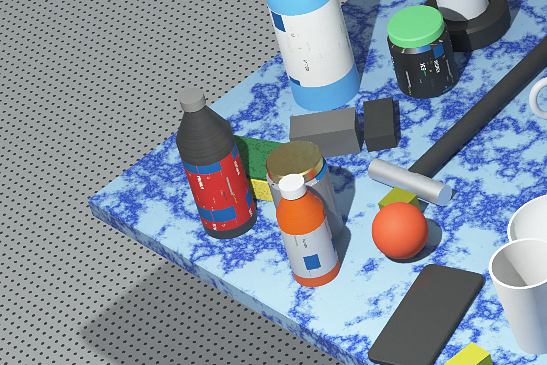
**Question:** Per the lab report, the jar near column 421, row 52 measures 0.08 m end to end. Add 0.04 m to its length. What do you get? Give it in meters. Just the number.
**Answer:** 0.12

